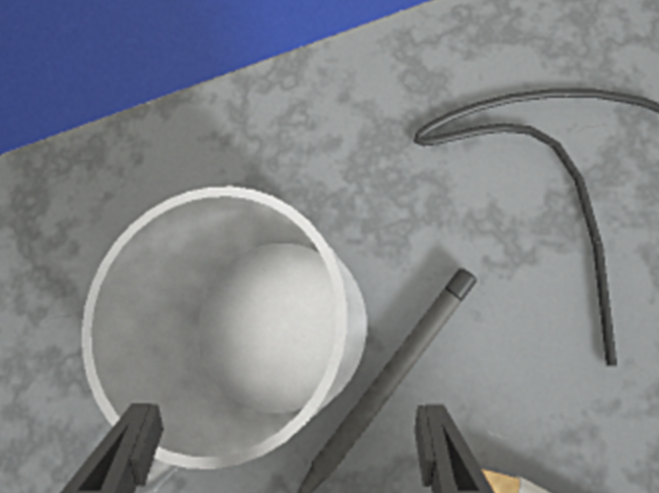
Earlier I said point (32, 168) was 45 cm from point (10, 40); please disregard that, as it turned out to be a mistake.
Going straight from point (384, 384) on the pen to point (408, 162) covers 11 cm.
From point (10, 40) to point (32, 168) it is 115 cm.
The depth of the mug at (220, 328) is 26 cm.
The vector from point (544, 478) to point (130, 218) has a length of 23 cm.
